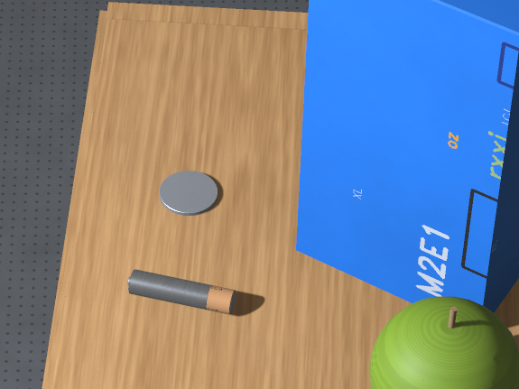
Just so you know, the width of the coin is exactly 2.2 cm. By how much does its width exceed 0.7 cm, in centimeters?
1.5

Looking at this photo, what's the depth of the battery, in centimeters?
85.8

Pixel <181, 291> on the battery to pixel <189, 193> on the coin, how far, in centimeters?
5.6

